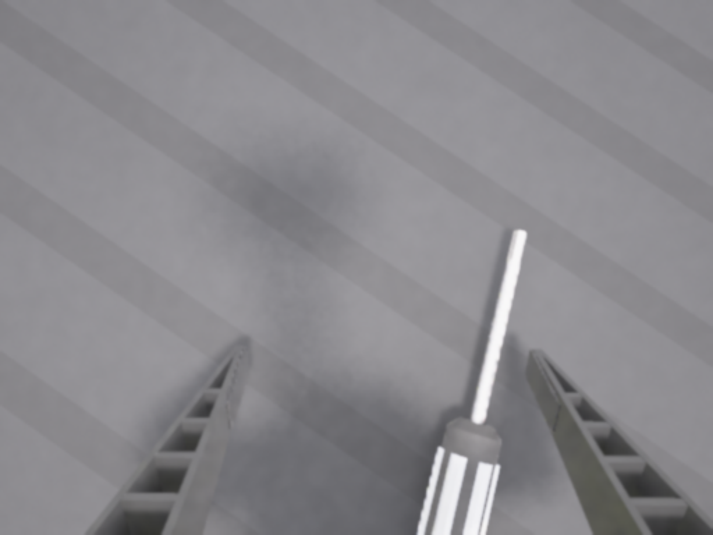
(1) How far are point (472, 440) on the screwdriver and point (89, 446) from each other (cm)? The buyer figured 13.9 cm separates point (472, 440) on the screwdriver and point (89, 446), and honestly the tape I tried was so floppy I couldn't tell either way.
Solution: Looks like 11.1 cm.
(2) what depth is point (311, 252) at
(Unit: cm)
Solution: 16.4 cm from the camera.
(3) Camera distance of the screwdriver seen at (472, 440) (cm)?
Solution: Depth: 14.1 cm.
